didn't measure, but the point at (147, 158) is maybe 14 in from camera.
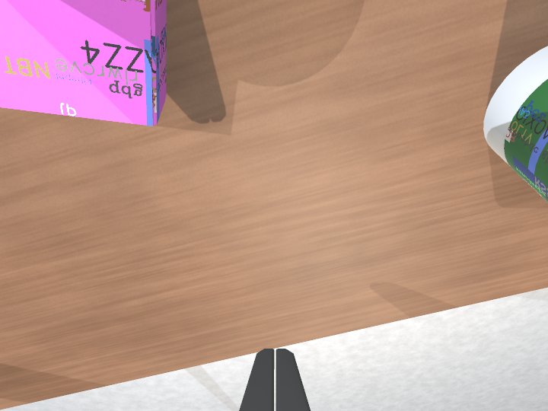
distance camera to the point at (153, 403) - 89.5 in
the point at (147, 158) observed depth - 5.7 in
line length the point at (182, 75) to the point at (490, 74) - 4.4 in
